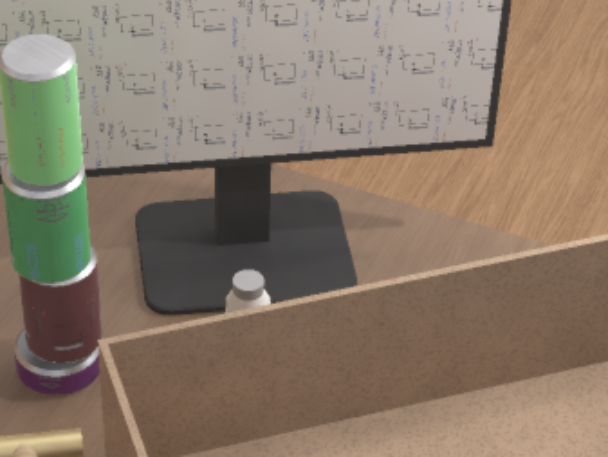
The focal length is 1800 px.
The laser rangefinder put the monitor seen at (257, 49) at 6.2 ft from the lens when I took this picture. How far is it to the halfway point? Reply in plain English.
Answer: That would be 3.1 ft.
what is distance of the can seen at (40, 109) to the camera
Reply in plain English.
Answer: That's 5.5 ft.
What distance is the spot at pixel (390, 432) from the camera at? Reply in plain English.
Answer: That's 6.2 ft.
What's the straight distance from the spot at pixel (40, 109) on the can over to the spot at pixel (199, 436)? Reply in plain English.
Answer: It comes to 1.3 ft.
